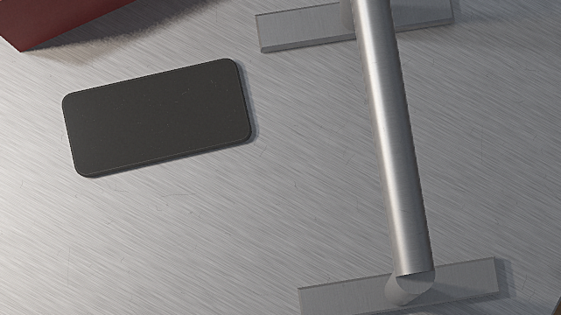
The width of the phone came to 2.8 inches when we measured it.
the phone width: 2.8 inches.
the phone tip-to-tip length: 5.7 inches.
